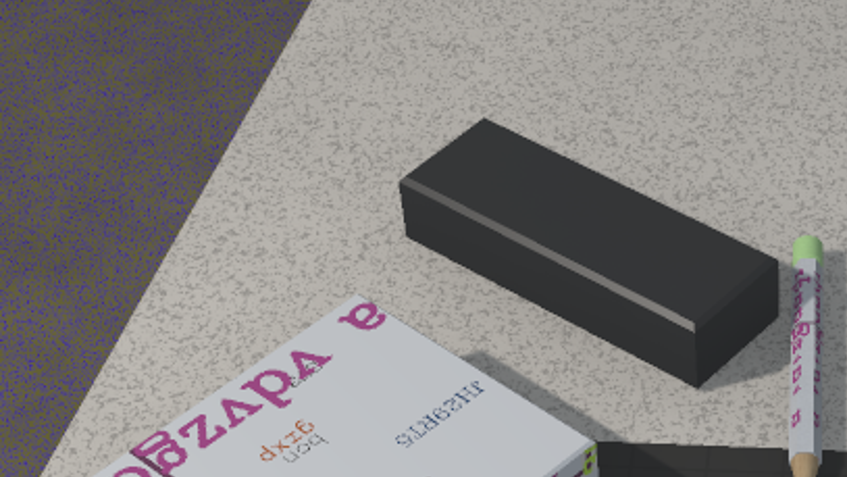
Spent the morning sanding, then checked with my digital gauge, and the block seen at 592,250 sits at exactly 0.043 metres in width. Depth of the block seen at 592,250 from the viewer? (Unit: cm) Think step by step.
Physical size ≈ 4.3 cm, as given
Opposite edges: (555, 312), (622, 185)
Size in pixels = √((622 − 555)² + (312 − 185)²) = 144 px
Focal length ≈ 2630 px
Distance from the camera = focal length × physical size ÷ size in pixels = 2630 × 4.3 ÷ 144 = 78.5 cm
